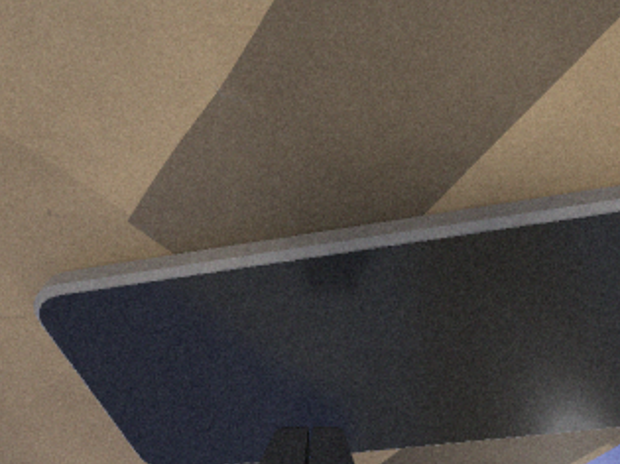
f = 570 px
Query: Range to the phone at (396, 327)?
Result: Estimated at 0.132 metres.
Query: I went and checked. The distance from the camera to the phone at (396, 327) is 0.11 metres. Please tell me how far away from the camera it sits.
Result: Using the given value, 0.11 metres.
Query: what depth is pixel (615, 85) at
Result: Depth: 0.087 metres.
